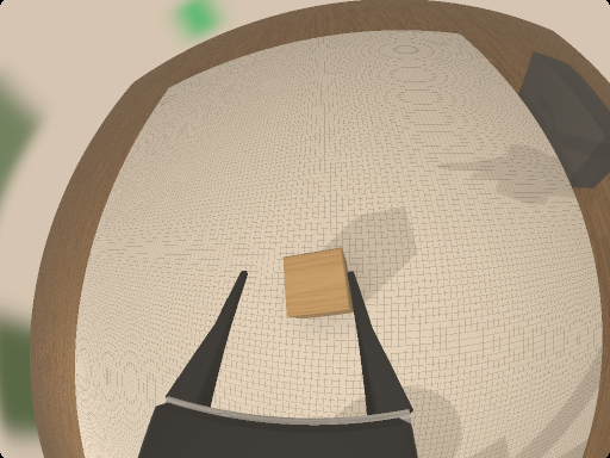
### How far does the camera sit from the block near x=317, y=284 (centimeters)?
Depth: 22.6 centimetres.

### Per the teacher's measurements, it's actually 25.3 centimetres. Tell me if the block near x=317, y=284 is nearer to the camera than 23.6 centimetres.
no

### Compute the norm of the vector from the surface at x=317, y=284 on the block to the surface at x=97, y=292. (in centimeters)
Straight line: 61.8 centimetres.

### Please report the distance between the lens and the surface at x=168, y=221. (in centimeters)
It's 45.5 centimetres away.

